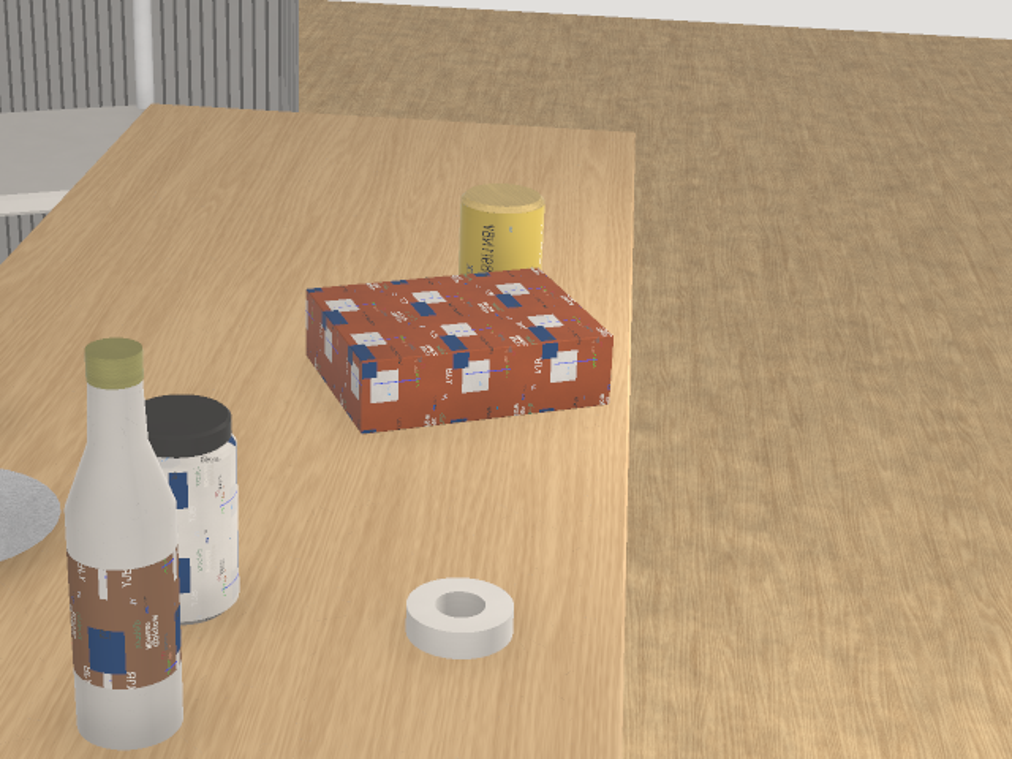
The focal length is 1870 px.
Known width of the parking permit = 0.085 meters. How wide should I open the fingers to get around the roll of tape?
approximately 0.065 meters
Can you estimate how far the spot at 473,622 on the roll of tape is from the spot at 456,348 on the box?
approximately 0.339 meters
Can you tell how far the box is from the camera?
approximately 1.441 meters
